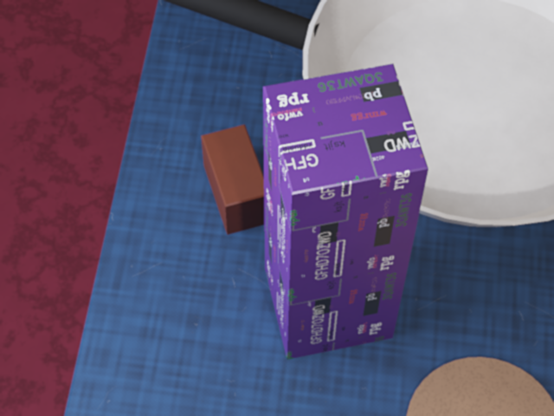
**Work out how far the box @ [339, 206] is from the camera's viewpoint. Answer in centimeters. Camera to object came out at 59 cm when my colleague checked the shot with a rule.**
Along the camera's viewing axis, the box @ [339, 206] is 59 cm out.

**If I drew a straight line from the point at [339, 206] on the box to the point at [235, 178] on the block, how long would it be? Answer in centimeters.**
The point at [339, 206] on the box and the point at [235, 178] on the block are 18 cm apart.

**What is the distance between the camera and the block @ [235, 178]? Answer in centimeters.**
The z-distance from the camera to the block @ [235, 178] is 76 cm.

